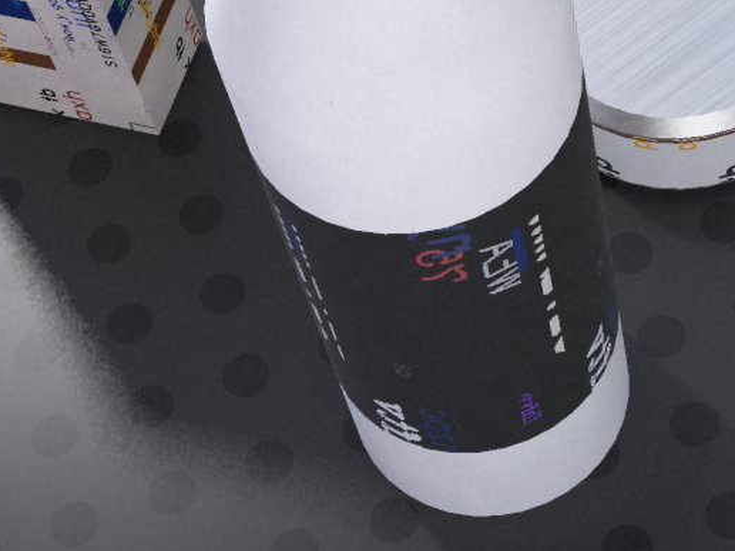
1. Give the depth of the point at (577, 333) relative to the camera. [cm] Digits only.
56.8
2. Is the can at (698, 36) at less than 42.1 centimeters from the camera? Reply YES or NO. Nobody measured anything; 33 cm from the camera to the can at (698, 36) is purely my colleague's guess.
NO
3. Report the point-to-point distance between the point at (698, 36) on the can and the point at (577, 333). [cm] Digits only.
12.2
